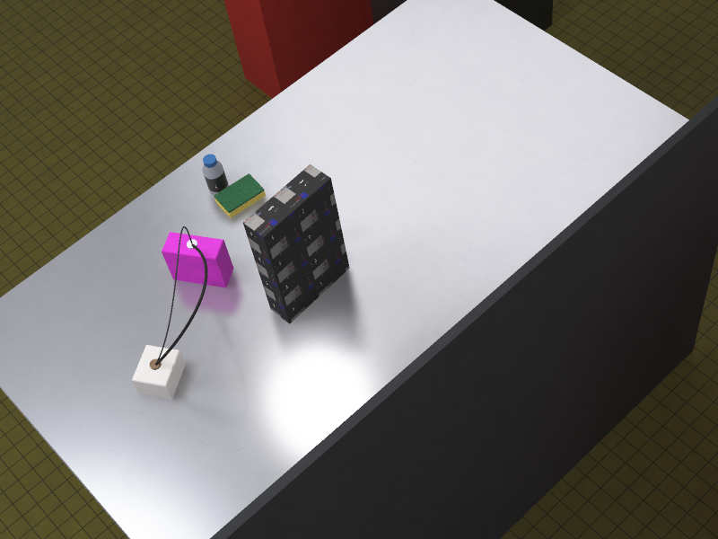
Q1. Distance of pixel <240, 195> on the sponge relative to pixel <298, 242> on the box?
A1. approx. 0.4 metres

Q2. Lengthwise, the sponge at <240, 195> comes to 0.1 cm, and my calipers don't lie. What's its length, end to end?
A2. I think there's been a mix-up: it looks like 0.1 metres, not 0.1 cm.

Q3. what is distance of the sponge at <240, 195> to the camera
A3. approx. 2.6 metres

